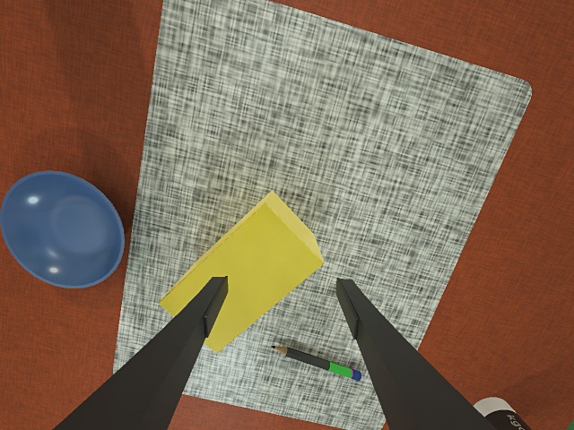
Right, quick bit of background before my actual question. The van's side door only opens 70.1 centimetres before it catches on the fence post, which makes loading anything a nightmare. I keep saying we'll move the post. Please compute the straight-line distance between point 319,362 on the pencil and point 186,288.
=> Roughly 18.3 centimetres.
